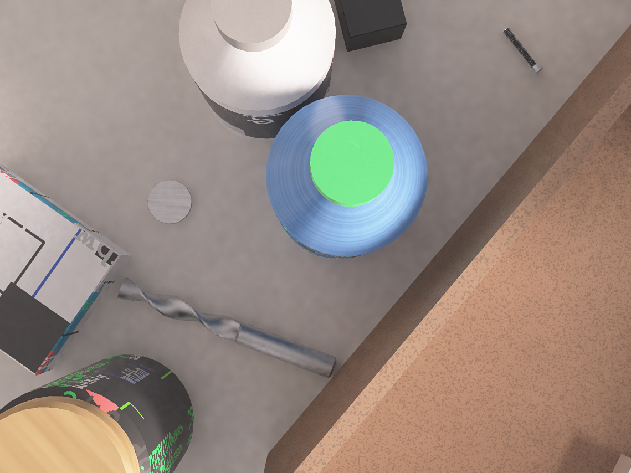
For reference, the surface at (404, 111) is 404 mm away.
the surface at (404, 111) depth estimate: 404 mm
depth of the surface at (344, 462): 395 mm
